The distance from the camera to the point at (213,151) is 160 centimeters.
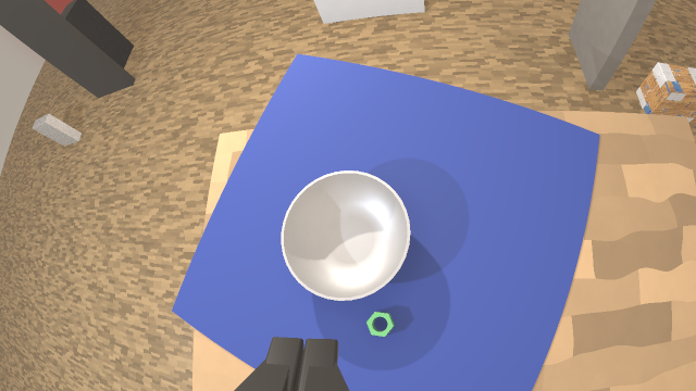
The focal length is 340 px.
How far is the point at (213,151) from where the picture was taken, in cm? Based on your figure, 160 centimeters.
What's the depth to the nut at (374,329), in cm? 33.9 centimeters from the camera.
